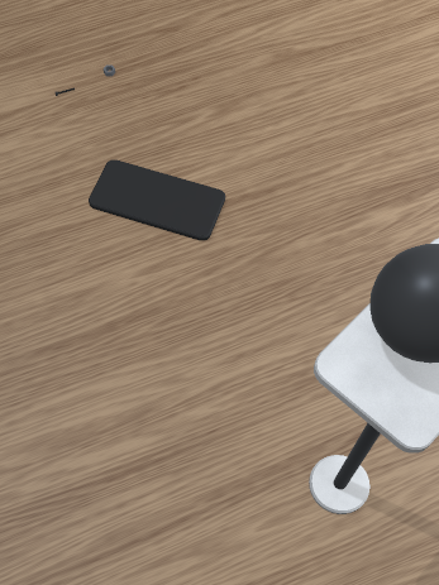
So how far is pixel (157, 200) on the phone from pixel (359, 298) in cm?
24.9 cm
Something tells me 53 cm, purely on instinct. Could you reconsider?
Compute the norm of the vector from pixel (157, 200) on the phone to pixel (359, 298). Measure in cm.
24.9 cm
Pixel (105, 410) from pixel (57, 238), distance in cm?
21.3 cm
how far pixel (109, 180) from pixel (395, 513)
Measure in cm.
47.4 cm
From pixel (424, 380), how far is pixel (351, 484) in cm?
30.7 cm
